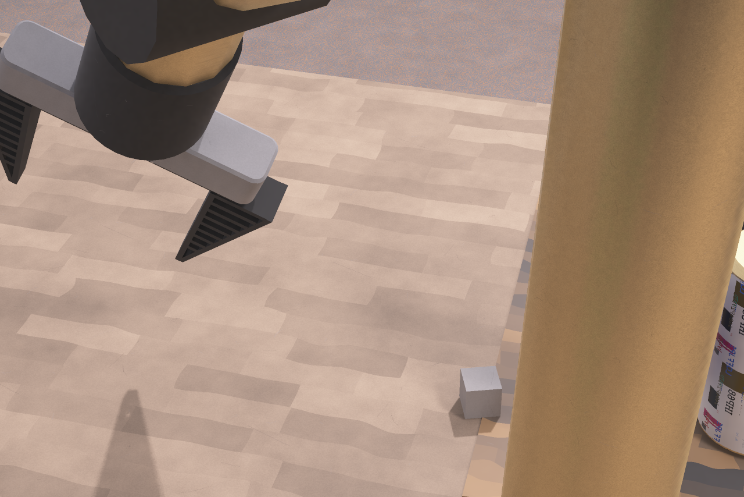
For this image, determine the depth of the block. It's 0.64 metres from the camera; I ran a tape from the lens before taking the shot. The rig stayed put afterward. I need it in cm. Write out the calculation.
Distance from the camera = 64.0 cm (from the question)
There's nothing to calculate: the depth is 64.0 cm.
